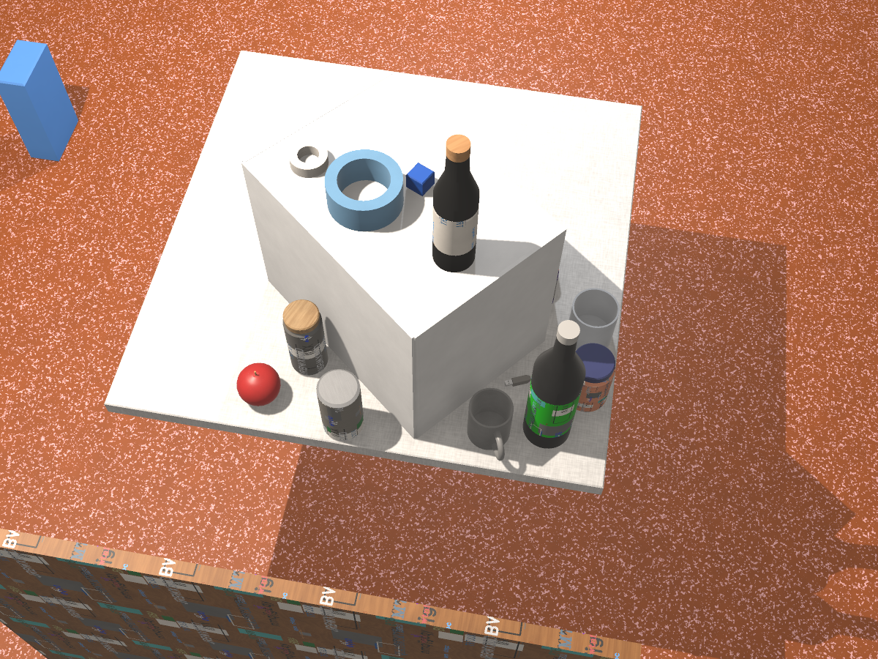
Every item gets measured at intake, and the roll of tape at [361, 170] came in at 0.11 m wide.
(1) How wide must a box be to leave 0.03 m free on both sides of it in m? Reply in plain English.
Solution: It works out to 0.17 m.
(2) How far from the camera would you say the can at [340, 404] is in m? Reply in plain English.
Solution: 1.57 m from the camera.
